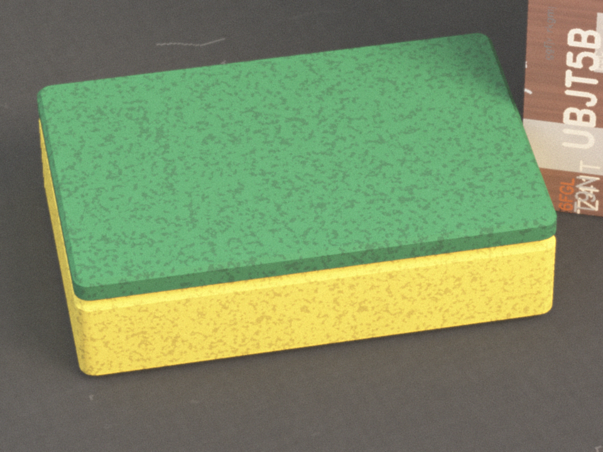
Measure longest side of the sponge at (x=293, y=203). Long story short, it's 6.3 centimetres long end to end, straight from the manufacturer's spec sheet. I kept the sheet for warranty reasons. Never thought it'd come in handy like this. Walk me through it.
Physical size = 6.3 cm (your figure)
There's nothing to calculate: the length is 6.3 cm.
